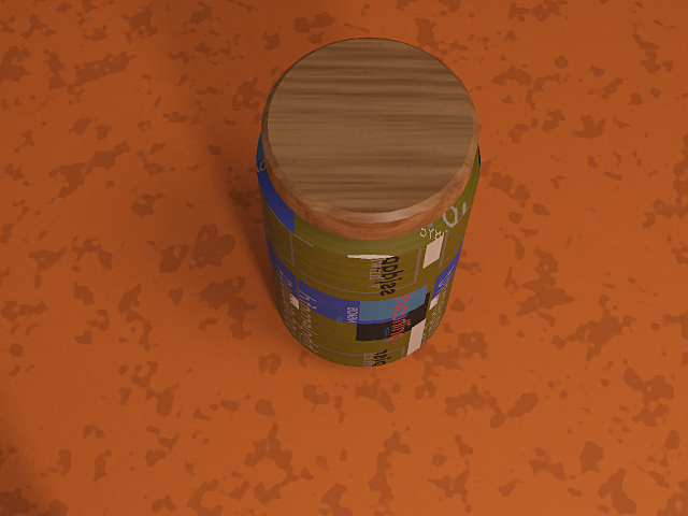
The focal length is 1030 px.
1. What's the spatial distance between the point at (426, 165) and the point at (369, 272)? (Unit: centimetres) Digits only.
3.9
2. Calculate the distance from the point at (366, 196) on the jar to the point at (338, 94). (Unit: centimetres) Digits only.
3.5
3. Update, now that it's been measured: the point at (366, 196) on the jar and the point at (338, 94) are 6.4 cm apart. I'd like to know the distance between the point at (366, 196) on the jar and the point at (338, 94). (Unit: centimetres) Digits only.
6.4
